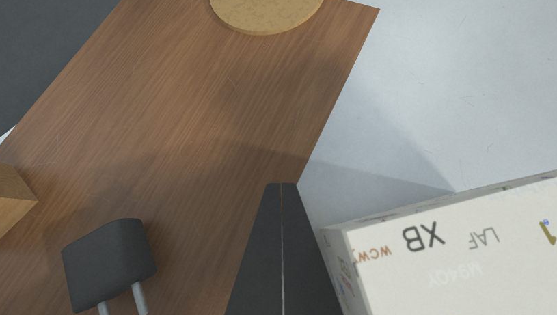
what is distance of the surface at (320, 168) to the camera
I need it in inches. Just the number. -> 5.5
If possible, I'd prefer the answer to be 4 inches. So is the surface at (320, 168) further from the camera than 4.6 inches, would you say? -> yep
